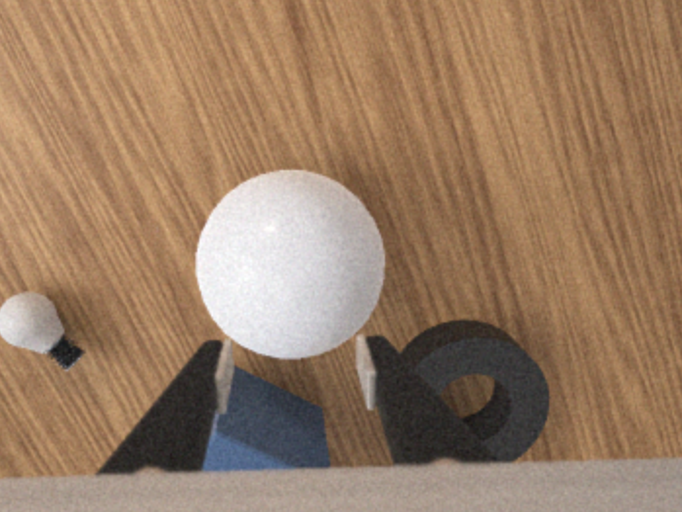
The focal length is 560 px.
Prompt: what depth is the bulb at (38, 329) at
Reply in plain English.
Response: Close to 21.2 centimeters.

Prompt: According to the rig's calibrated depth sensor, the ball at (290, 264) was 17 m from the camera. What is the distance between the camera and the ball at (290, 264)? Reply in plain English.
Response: Roughly 16.7 centimeters. The 17 m figure must have the wrong number or unit.

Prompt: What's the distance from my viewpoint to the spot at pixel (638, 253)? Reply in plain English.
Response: Its depth is about 25.1 centimeters.

